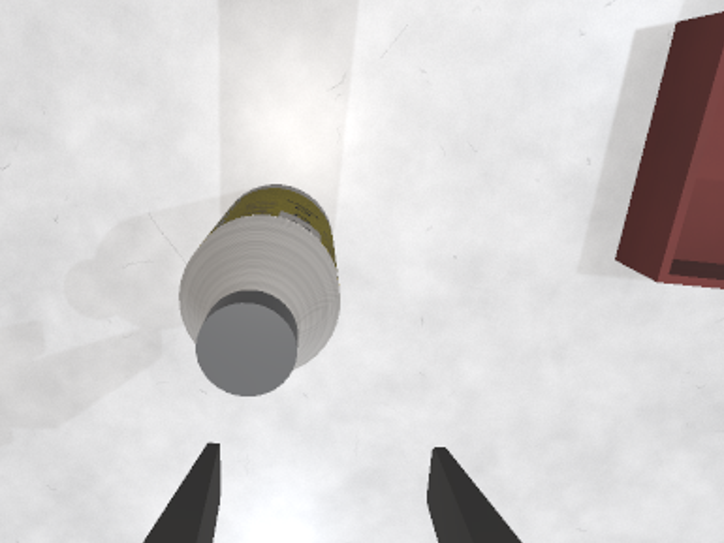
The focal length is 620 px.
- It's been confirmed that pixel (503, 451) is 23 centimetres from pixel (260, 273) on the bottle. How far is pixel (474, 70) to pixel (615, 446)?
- 23 centimetres.
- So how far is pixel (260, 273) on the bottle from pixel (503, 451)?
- 23 centimetres.
